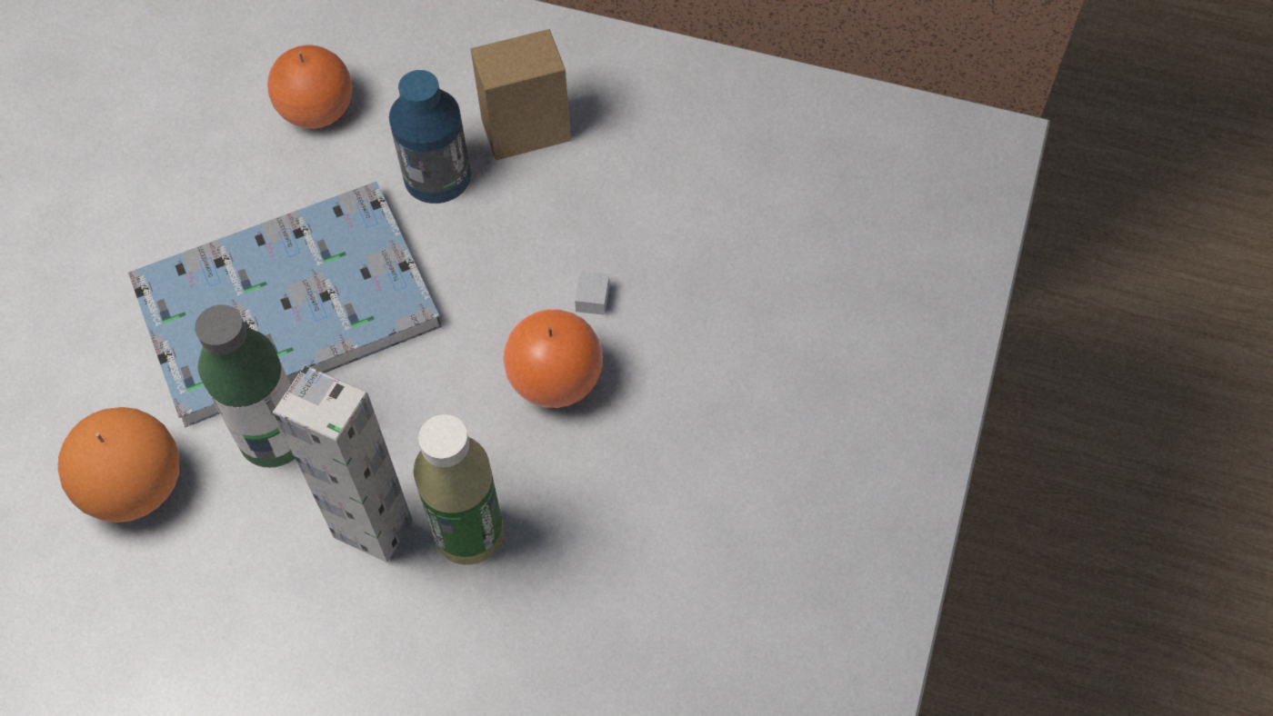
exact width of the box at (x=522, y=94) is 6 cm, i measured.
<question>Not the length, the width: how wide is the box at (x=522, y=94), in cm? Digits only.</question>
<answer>6</answer>
